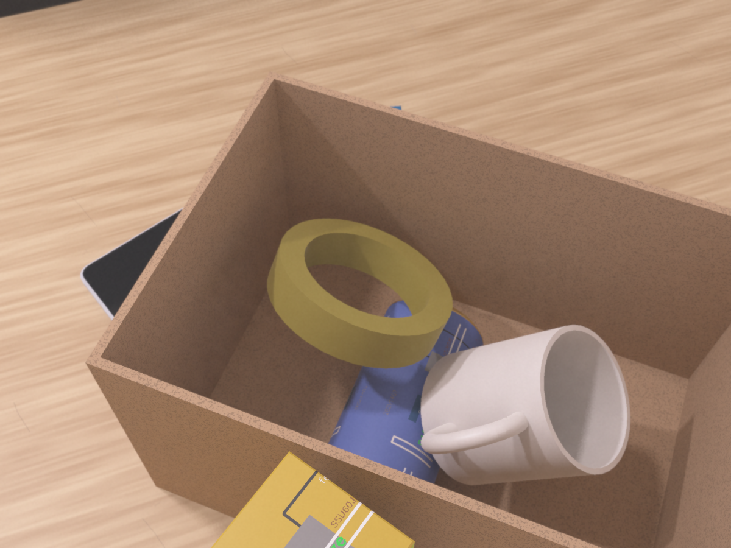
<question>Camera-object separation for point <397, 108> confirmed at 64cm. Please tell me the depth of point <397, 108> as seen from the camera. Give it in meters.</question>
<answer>0.64 m</answer>
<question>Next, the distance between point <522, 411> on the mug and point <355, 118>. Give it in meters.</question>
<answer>0.187 m</answer>
